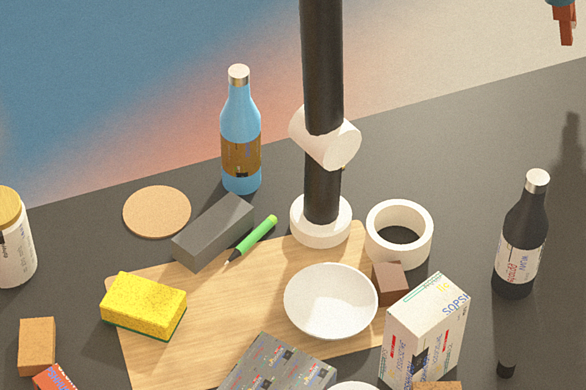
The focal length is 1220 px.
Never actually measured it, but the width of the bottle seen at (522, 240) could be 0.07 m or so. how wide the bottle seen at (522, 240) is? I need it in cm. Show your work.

Distance ≈ 165.7 cm
Edges: (502, 229), (545, 239)
Size in pixels = √((545 − 502)² + (239 − 229)²) = 44 px
Actual size = distance × size in pixels / focal length = 165.7 × 44 / 1220 = 6.0 cm
